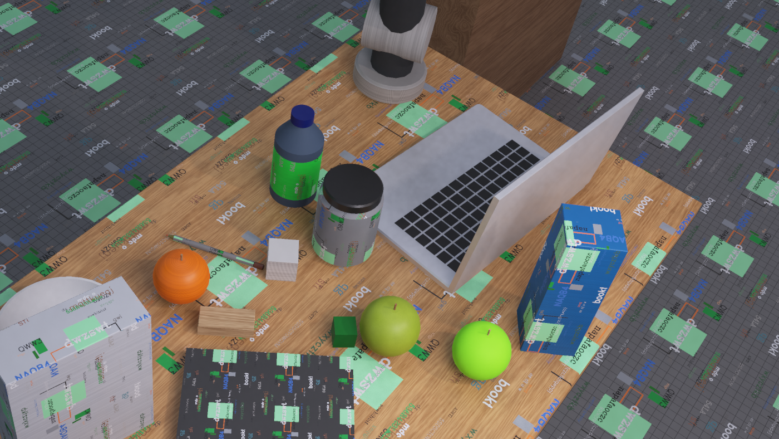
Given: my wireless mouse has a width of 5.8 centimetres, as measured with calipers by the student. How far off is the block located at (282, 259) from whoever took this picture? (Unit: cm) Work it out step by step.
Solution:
Real size ~ 3.8 cm
Edges: (267, 258), (297, 260)
Apparent size = sqrt((297 - 267)**2 + (260 - 258)**2) = 30 px
Focal length ~ 1010 px
Depth = focal length * real size / apparent size = 1010 * 3.8 / 30 = 127.9 cm
